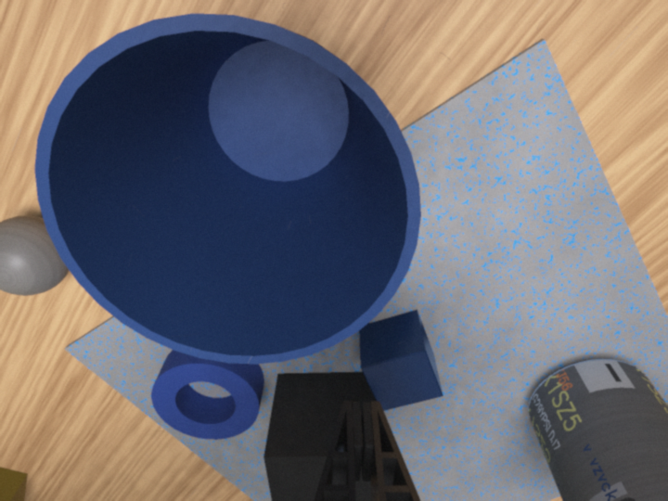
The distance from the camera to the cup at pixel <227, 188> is 19.3 centimeters.
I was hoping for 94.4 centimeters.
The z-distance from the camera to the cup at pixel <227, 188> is 19.3 centimeters.
